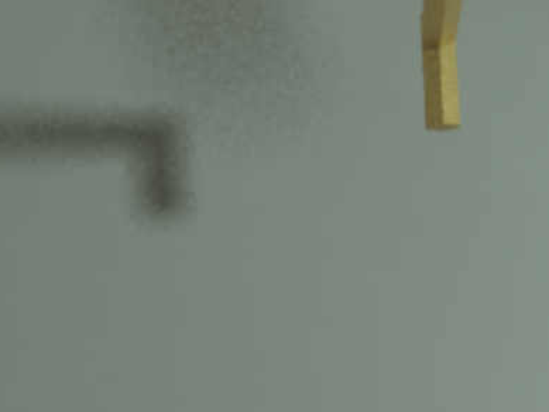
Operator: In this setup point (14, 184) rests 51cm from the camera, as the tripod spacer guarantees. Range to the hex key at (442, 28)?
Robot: approx. 36.3cm
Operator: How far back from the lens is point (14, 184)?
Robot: 51cm
